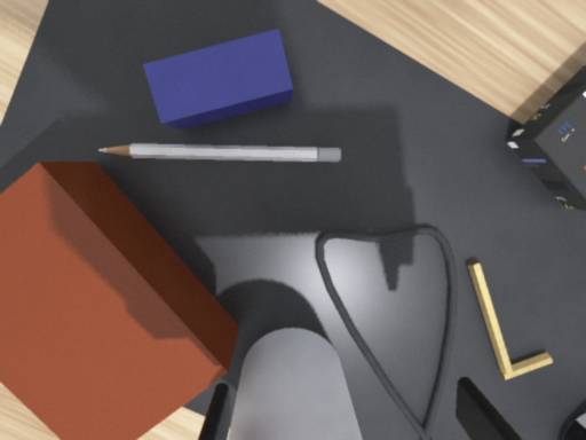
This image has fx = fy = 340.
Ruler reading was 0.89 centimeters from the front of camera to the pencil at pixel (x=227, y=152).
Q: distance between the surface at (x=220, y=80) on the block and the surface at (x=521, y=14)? Approx. 18 centimeters
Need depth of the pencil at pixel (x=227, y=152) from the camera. About 19.8 centimeters, going by the photo. Is 0.89 centimeters a typo?
